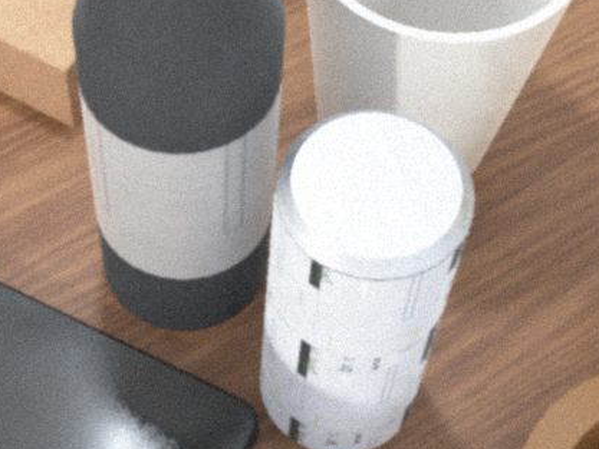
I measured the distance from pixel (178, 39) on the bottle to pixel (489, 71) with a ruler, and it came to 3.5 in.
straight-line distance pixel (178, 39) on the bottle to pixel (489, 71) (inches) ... 3.5
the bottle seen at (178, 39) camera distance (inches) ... 10.5
